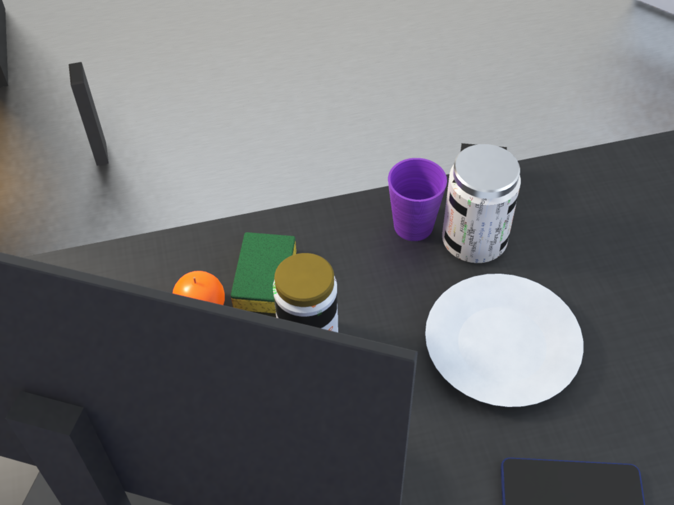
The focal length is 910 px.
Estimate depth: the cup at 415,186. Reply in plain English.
The range from the camera to the cup at 415,186 is 116.5 cm.
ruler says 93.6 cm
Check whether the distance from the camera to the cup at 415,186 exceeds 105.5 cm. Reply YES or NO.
NO
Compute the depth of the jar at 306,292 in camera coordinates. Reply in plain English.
The jar at 306,292 sits 77.2 cm from the camera.
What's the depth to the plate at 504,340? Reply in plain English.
Seen from the camera, the plate at 504,340 lies at a depth of 86.1 cm.
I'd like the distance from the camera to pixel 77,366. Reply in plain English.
The camera is separated from pixel 77,366 by 53.2 cm.
